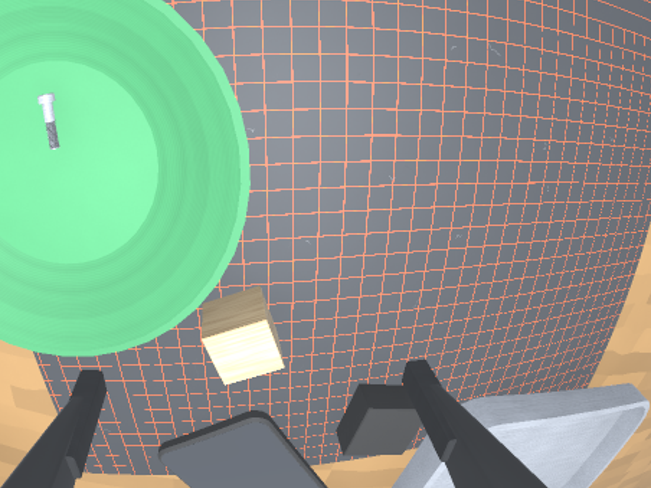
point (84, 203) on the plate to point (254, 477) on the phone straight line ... 18 cm
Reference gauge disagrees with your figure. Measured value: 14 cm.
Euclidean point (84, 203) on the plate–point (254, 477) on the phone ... 14 cm
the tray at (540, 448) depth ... 23 cm
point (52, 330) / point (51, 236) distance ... 3 cm
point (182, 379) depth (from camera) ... 15 cm
